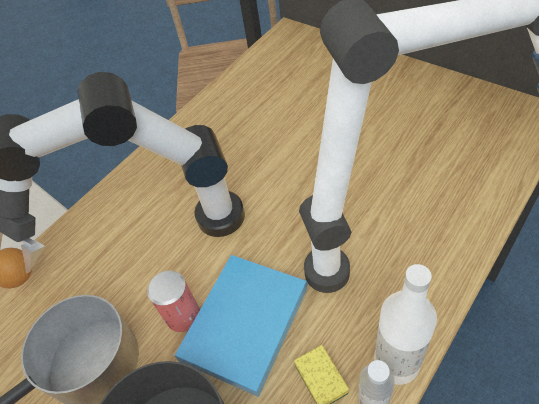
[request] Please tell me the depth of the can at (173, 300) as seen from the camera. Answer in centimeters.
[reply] 82.3 cm
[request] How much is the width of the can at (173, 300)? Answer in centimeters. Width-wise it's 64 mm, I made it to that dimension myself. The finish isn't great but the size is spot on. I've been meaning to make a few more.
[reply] 6.4 cm
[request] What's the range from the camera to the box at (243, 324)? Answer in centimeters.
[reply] 88.1 cm
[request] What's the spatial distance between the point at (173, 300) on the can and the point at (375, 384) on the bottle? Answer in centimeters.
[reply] 34.6 cm
